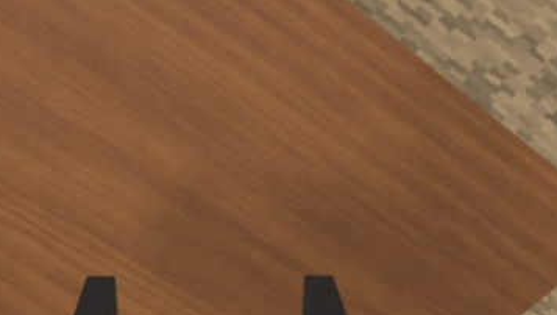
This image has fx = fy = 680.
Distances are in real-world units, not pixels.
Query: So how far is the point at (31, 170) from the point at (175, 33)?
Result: 7 cm
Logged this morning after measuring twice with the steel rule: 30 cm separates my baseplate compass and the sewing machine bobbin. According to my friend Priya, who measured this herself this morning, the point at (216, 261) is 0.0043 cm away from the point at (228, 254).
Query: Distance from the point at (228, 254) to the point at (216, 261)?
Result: About 0.5 cm, going by the photo. Is 0.0043 cm a typo?
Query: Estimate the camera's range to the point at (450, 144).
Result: 23.4 cm
